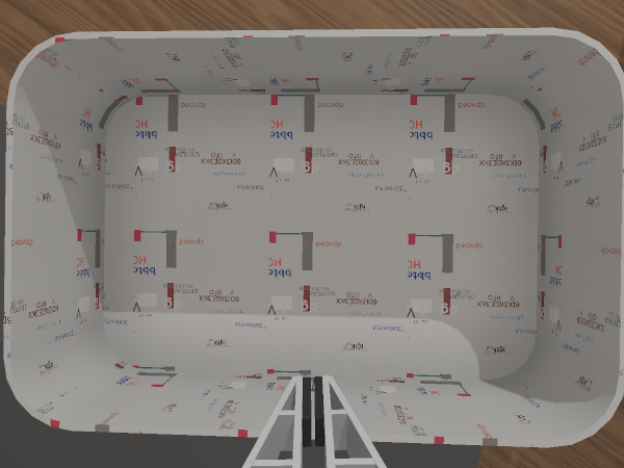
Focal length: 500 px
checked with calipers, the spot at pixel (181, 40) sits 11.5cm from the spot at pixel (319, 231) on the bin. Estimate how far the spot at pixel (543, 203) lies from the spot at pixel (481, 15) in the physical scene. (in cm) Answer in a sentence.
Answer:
Measured in 3D, the distance from the spot at pixel (481, 15) to the spot at pixel (543, 203) is 10.4 cm.
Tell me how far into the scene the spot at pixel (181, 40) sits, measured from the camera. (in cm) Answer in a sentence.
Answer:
Seen from the camera, the spot at pixel (181, 40) lies at a depth of 19 cm.
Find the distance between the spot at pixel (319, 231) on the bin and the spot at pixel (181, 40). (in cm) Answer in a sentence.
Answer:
A straight line from the spot at pixel (319, 231) on the bin to the spot at pixel (181, 40) would be 11.5 cm long.
